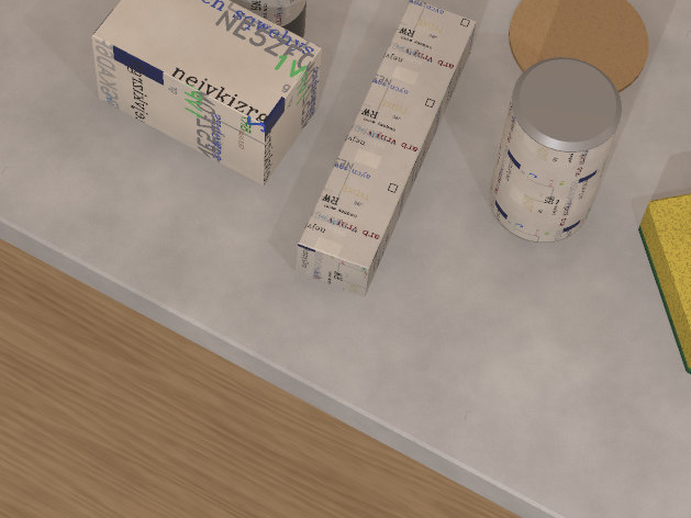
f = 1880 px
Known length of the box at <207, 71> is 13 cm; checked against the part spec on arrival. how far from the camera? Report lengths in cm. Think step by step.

Physical span ≈ 13.0 cm (your figure)
Endpoints: (105, 18), (305, 123)
Span in pixels = sqrt((305 - 105)^2 + (123 - 18)^2) = 226 px
Distance = focal length * physical span / span in pixels = 1880 * 13.0 / 226 = 108.1 cm
